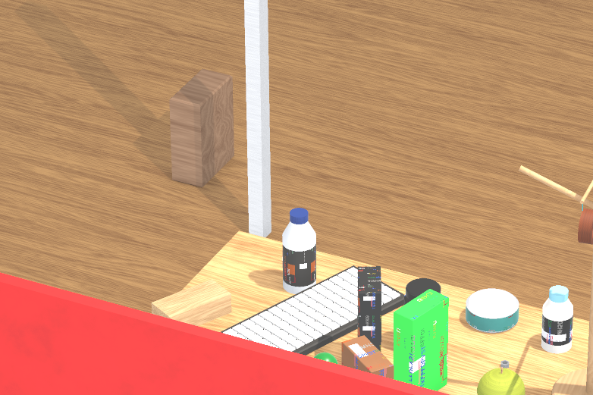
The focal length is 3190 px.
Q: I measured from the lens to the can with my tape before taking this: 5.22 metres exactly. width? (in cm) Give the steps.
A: Depth = 522.0 cm, as given
Edges: (465, 310), (518, 310)
Size in the image = 518 - 465 = 53 px
Physical size = depth * size in the image / focal length = 522.0 * 53 / 3190 = 8.7 cm
